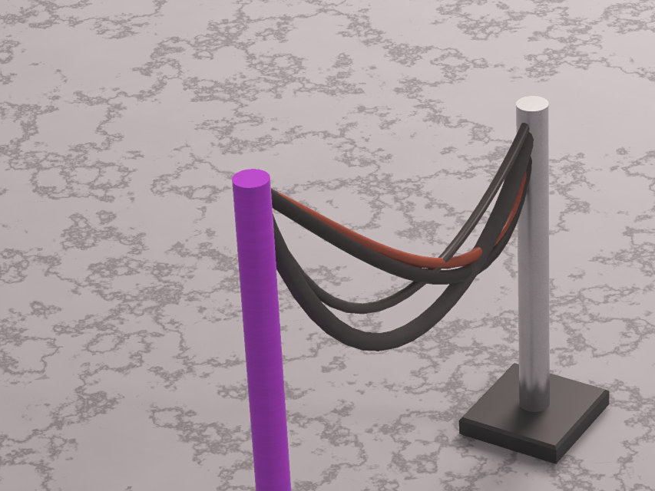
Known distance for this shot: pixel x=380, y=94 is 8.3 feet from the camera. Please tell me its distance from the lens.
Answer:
8.3 feet
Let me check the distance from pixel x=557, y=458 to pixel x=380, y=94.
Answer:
Roughly 2.1 feet
